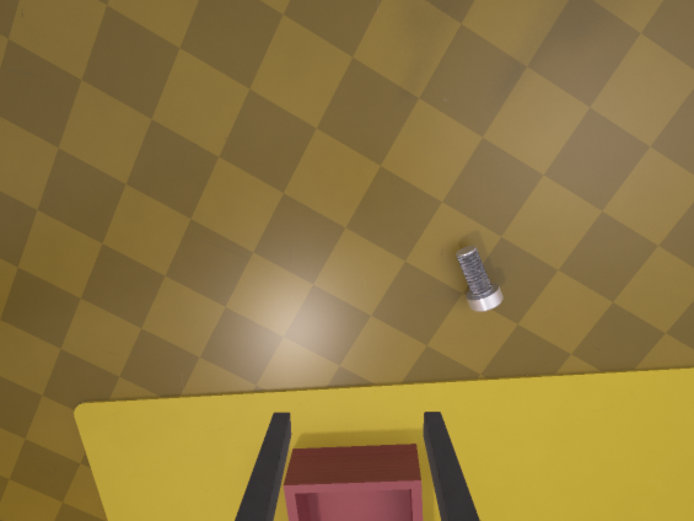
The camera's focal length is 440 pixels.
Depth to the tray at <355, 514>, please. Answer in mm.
388
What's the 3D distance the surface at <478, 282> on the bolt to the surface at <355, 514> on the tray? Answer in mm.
244
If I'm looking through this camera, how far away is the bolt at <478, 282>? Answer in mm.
306
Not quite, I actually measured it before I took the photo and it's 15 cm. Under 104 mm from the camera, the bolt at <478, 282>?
No.
